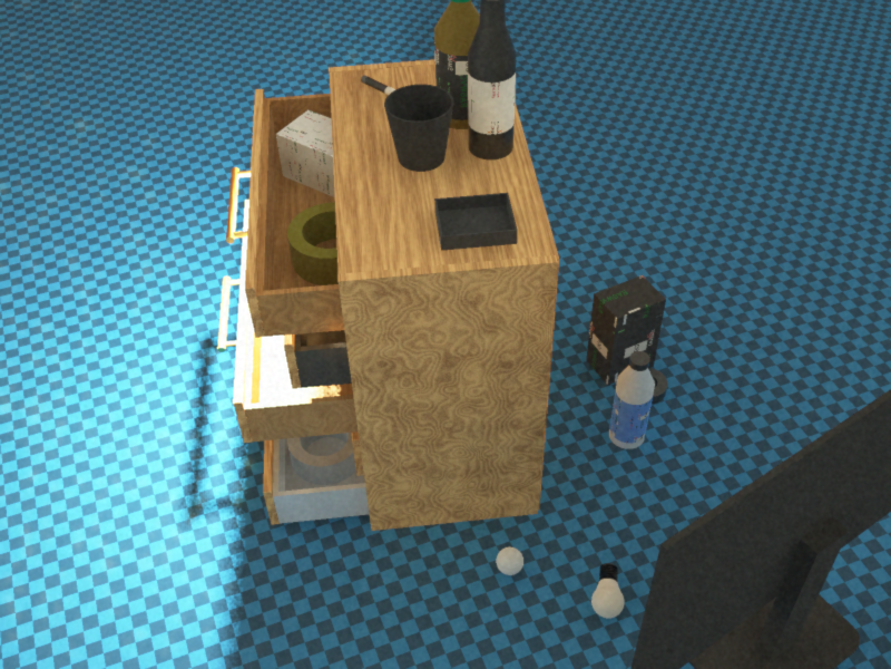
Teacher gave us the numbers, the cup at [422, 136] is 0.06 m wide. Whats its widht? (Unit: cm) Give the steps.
Physical size ≈ 6.0 cm (as stated)
So the width is 6.0 cm.
